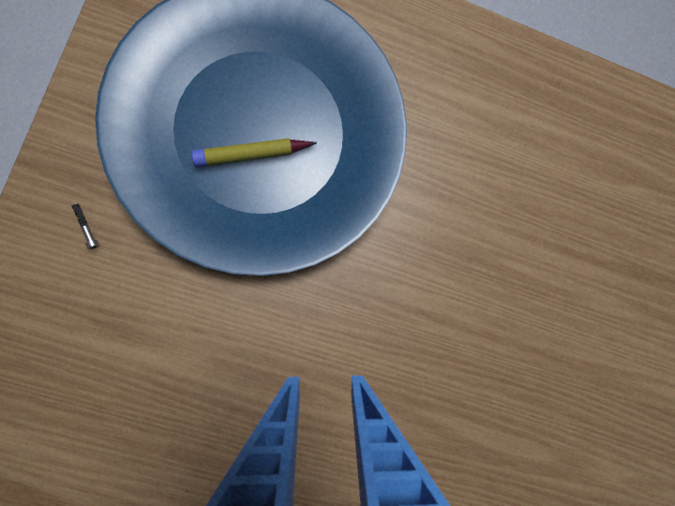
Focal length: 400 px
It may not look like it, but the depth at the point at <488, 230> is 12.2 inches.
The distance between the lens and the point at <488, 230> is 12.2 inches.
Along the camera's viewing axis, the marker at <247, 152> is 10.8 inches out.
